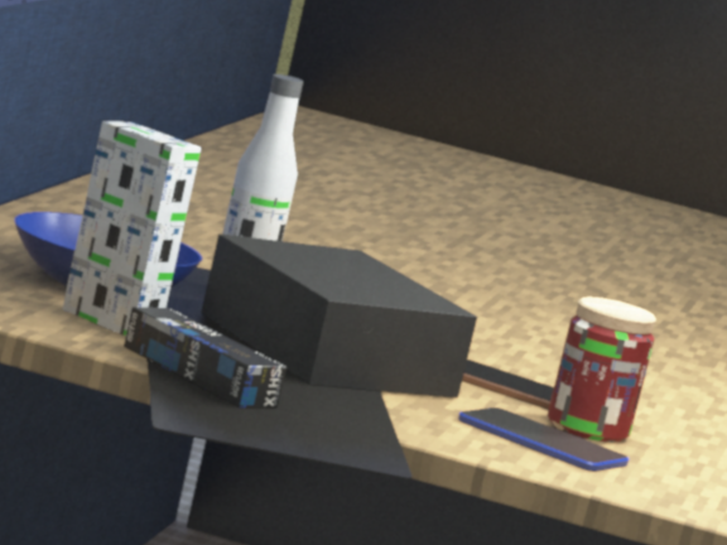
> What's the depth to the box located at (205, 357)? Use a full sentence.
The box located at (205, 357) has a depth from the camera of 2.78 metres.
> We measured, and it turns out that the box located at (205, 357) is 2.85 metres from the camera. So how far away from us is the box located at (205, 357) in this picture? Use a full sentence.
The depth at the box located at (205, 357) is 2.85 metres.
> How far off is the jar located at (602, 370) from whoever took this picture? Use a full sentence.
The depth at the jar located at (602, 370) is 2.99 metres.
